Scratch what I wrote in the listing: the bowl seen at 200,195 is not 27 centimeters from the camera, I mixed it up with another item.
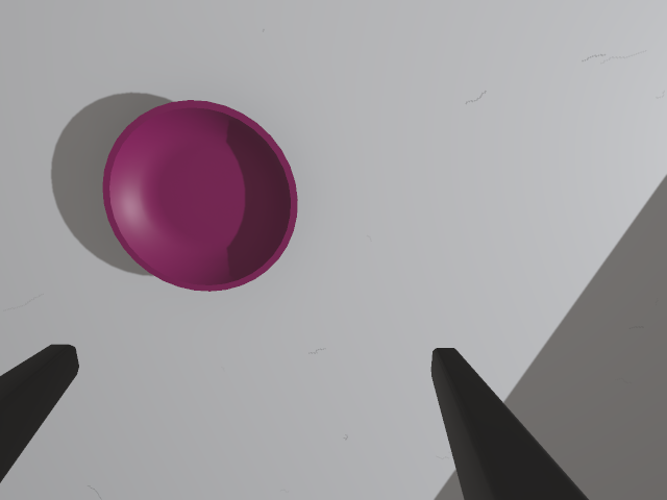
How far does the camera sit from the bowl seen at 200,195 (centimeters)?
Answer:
Depth: 23.1 centimeters.
